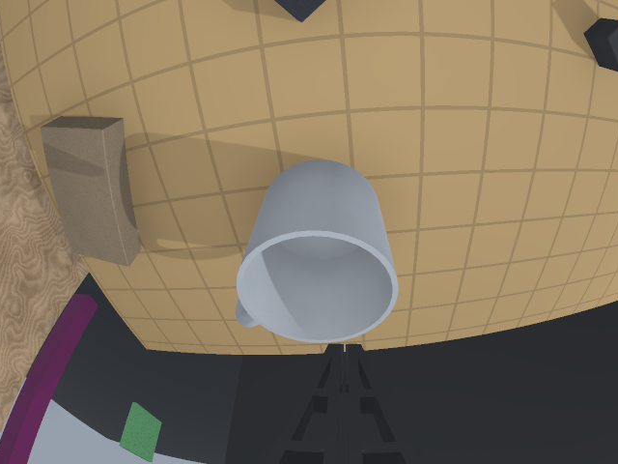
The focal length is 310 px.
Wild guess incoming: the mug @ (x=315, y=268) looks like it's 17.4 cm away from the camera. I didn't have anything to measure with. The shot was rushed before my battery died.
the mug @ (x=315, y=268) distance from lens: 23 cm
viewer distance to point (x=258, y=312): 17.1 cm
